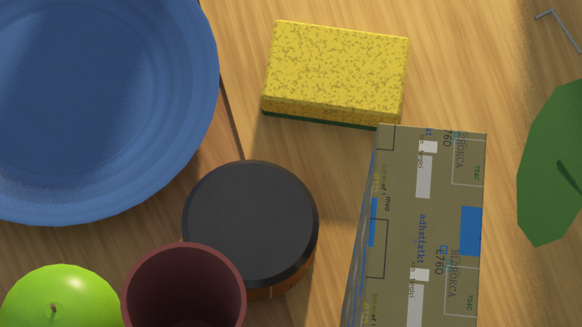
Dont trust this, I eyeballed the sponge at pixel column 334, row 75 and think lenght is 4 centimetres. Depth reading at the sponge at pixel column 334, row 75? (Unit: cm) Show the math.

True span ≈ 8.9 cm
Edge pixels: (266, 66), (403, 86)
Apparent span = √((403 - 266)² + (86 - 66)²) = 138 px
Focal length ≈ 1470 px
Distance = focal length × true span / apparent span = 1470 × 8.9 / 138 = 94.8 cm
